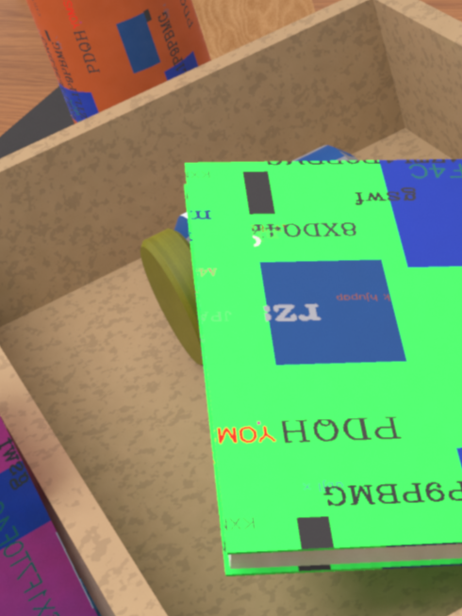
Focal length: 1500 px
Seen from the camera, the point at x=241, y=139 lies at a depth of 72 cm.
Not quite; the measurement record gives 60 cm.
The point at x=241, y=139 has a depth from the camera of 60 cm.
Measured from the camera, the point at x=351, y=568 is 38 cm away.
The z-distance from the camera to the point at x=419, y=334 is 44 cm.
